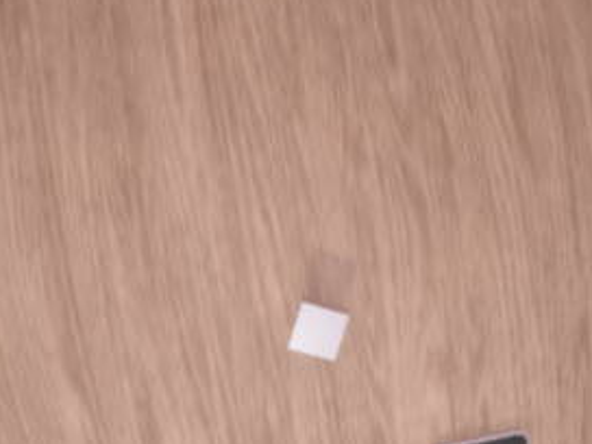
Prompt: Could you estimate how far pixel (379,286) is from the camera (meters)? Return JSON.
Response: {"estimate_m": 0.34}

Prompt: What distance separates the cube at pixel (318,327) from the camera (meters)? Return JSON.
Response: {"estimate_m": 0.32}

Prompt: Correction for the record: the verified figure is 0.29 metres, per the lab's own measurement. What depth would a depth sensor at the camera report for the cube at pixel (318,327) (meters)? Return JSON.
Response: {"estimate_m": 0.29}

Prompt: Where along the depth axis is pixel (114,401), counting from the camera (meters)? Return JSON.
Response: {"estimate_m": 0.32}

